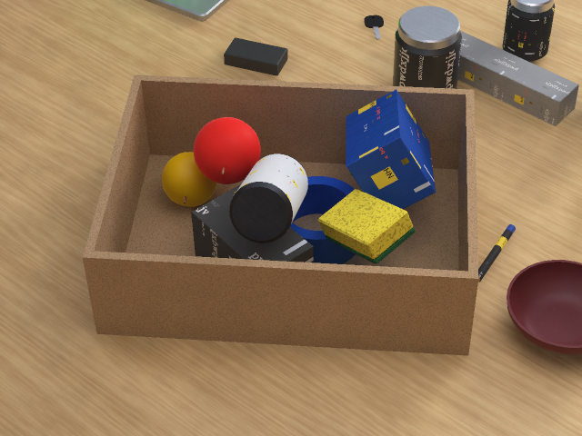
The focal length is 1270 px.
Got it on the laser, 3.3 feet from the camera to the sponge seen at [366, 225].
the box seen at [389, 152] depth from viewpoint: 3.4 feet
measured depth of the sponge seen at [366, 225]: 3.3 feet
